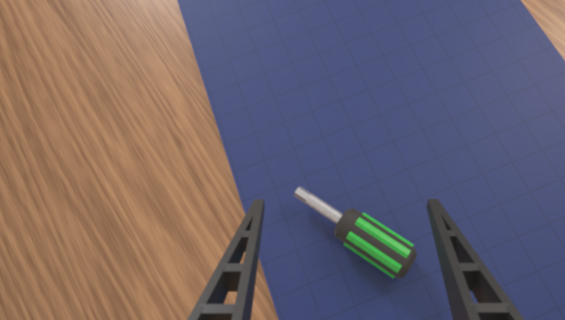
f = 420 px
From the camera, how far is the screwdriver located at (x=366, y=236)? 256 mm
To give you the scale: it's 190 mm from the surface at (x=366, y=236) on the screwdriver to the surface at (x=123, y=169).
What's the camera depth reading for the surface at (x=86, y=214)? 321 mm
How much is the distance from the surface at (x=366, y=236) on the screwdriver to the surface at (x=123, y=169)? 190 mm
